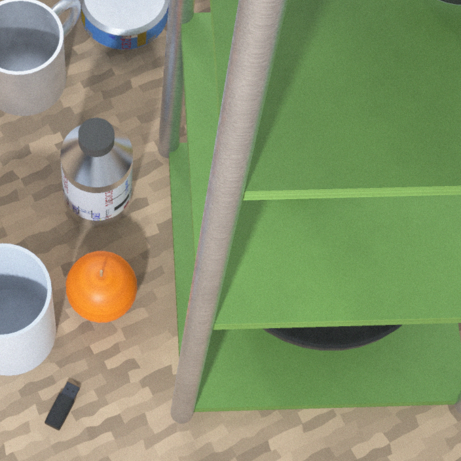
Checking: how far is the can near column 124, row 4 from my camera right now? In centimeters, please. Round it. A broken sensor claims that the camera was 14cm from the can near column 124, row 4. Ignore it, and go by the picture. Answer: 126cm
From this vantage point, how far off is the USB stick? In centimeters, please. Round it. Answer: 113cm
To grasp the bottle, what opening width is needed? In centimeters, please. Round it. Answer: 6cm
